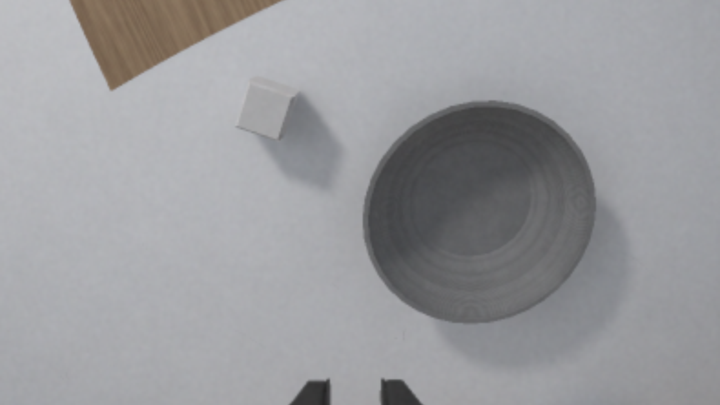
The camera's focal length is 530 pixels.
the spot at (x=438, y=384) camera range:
36.2 cm
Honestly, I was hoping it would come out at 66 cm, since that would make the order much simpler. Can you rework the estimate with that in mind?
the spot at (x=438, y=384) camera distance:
36.2 cm
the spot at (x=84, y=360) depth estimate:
36.5 cm
